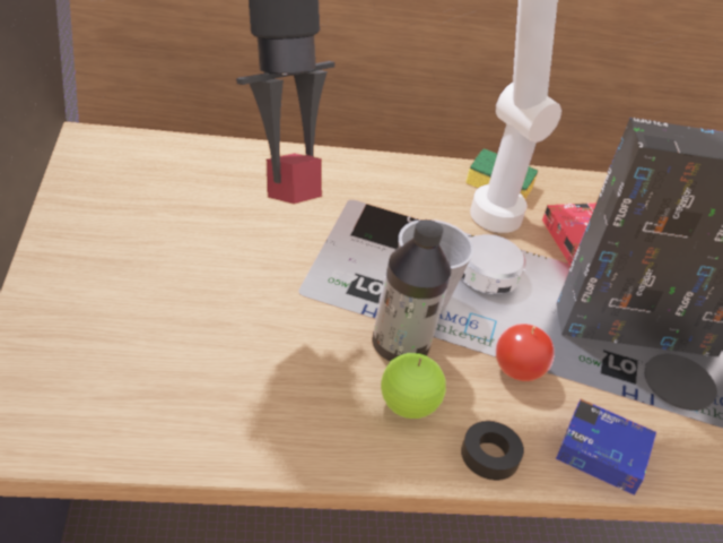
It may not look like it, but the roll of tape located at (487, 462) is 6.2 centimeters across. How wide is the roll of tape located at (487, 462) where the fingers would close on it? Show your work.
Physical size = 6.2 cm (from the question)
There's nothing to calculate: the width is 6.2 cm.
